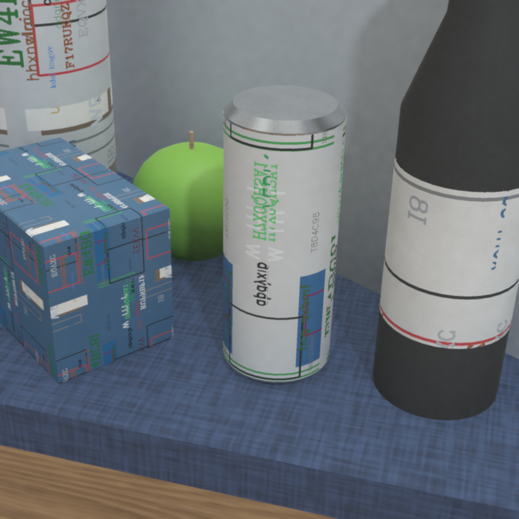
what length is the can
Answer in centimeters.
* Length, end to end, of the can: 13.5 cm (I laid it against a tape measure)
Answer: 13.5 cm
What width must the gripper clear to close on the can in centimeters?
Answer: 5 cm
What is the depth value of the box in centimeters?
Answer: 38.8 cm
